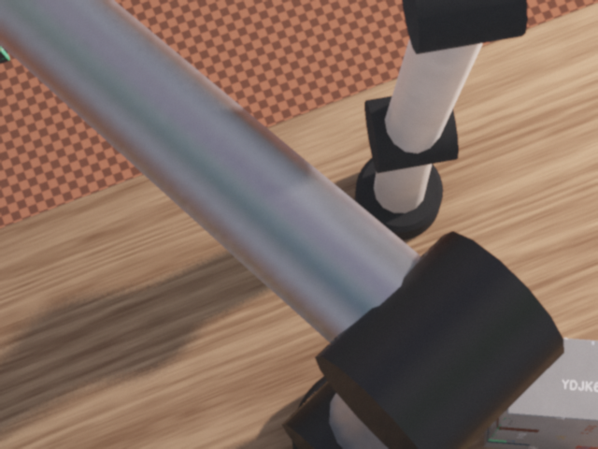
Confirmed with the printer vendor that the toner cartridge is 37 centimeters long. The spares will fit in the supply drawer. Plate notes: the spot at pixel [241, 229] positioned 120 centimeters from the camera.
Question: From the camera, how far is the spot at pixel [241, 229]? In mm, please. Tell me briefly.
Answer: 1200 millimetres, as you mentioned.

